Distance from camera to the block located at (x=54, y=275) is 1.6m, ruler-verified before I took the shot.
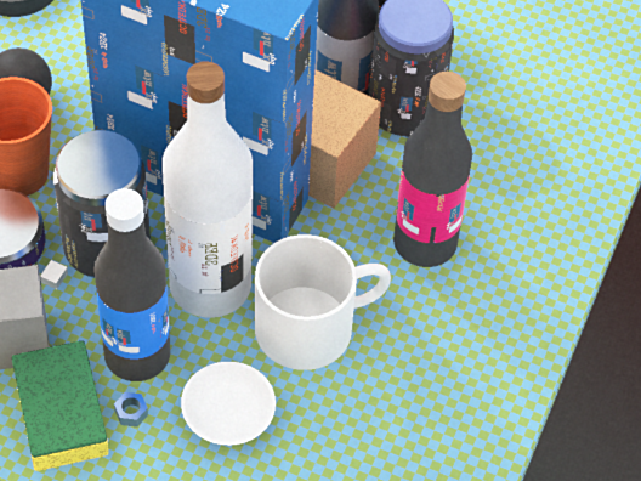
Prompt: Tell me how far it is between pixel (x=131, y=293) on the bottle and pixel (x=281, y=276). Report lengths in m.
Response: 0.19m

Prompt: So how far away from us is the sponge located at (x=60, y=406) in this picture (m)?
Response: 1.5m.

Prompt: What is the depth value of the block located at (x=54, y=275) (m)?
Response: 1.6m from the camera.

